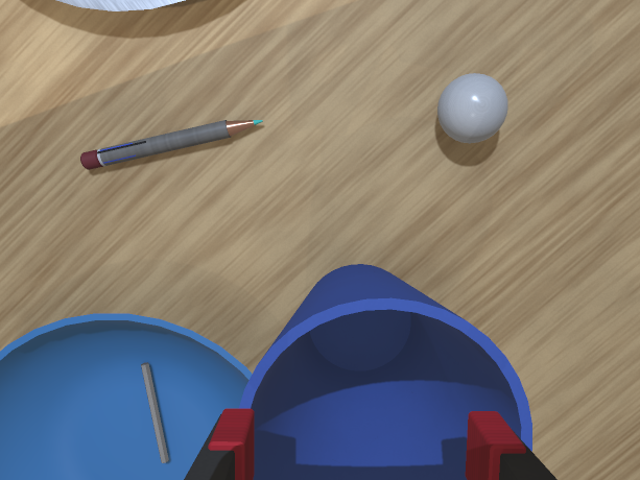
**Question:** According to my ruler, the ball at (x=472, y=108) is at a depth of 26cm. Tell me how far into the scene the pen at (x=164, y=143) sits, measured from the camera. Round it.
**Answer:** About 29cm

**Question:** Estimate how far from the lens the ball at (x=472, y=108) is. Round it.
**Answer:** 26cm

